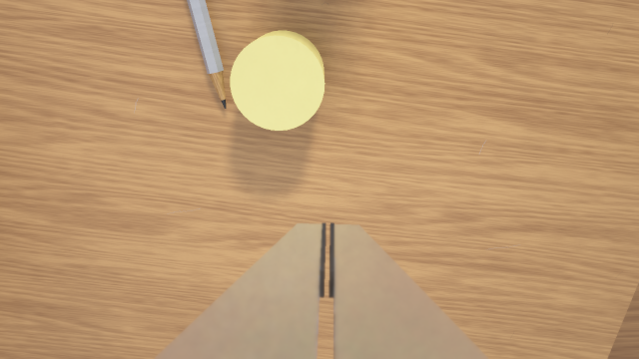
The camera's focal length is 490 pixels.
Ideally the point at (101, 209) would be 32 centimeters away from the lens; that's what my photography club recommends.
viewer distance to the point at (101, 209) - 24.2 centimeters
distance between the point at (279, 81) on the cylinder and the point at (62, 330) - 19.2 centimeters
